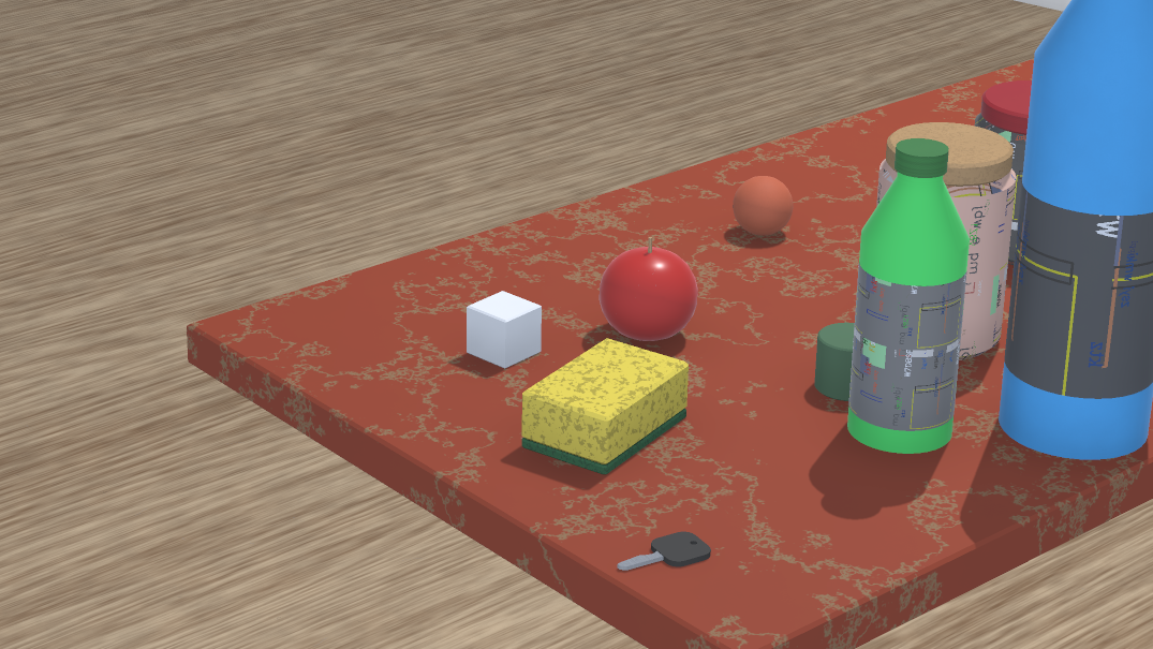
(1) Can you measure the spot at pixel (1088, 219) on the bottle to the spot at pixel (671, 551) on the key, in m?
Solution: 0.3 m
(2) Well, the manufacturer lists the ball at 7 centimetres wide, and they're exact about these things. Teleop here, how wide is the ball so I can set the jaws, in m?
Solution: 0.07 m
